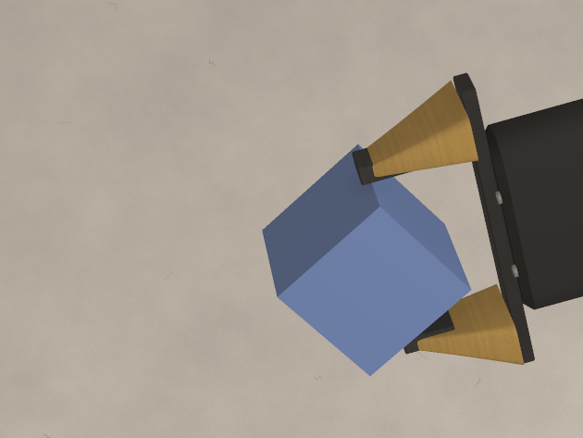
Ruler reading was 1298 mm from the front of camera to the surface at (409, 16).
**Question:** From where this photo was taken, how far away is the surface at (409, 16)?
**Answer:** 1298 mm

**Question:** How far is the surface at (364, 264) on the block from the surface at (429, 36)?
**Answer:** about 378 mm

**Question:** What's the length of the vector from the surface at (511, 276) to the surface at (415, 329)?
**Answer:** about 62 mm

